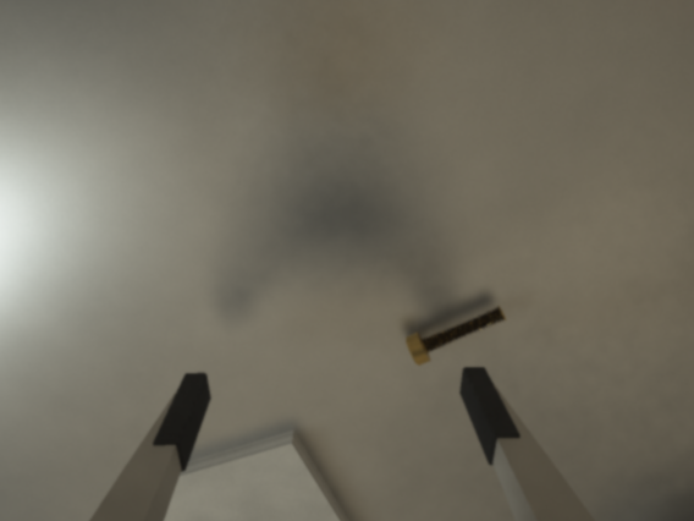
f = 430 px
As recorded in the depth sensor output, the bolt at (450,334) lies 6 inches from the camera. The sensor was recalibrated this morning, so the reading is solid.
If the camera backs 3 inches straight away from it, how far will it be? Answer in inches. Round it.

9 inches.

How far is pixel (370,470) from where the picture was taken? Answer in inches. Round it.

Roughly 8 inches.

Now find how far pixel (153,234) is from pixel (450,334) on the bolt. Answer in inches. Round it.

Roughly 4 inches.

